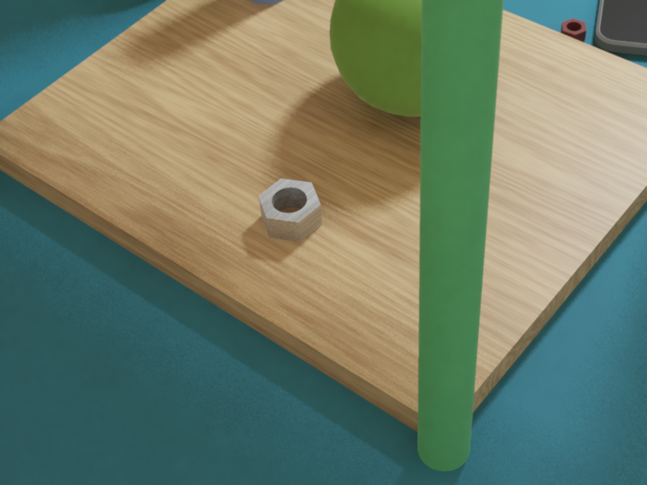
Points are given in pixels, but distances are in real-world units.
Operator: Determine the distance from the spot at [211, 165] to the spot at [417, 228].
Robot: about 4.3 inches
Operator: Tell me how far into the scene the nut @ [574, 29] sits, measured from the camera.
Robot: about 24.9 inches
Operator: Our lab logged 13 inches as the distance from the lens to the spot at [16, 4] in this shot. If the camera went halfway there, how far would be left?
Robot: 6.5 inches
